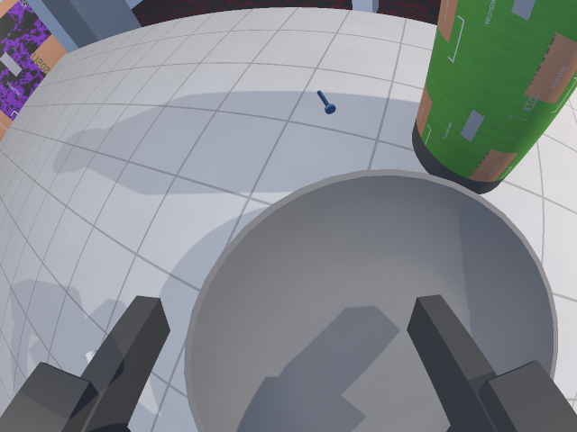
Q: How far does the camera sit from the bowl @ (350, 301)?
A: 11.3 centimetres.
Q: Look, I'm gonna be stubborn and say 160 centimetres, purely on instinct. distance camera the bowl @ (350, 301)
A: 11.3 centimetres.
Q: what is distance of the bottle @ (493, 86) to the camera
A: 6.5 centimetres.
